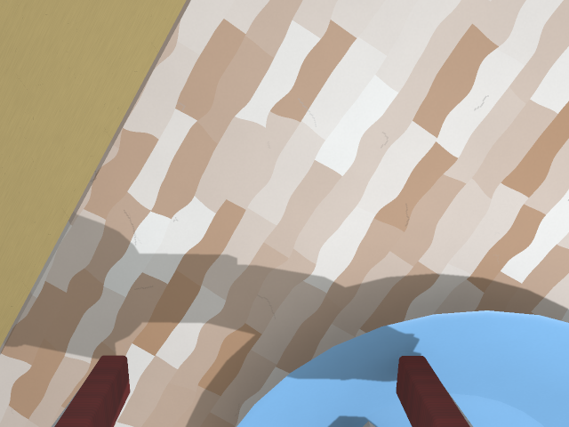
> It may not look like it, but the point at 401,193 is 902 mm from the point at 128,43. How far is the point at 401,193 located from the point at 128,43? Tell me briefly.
Straight line: 902 mm.
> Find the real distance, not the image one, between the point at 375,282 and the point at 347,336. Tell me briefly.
Straight line: 23 mm.
